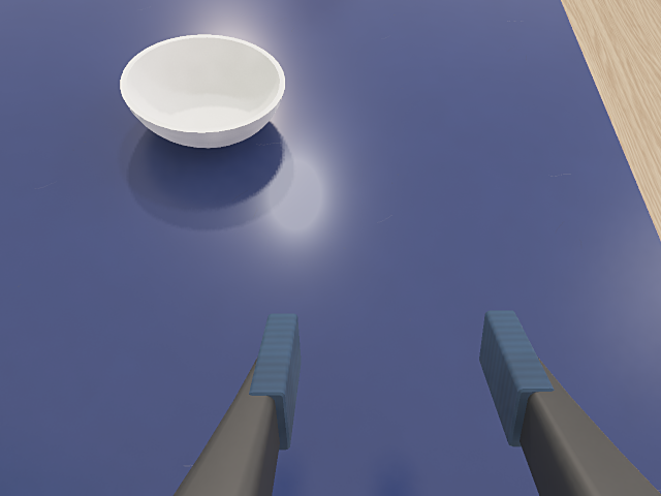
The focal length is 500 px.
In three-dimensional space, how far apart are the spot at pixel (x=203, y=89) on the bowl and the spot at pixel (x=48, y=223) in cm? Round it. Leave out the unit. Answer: 12
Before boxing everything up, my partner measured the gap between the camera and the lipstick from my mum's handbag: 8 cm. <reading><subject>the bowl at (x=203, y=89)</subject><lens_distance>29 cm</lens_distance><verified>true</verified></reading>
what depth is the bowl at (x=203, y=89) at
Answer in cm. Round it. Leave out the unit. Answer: 29
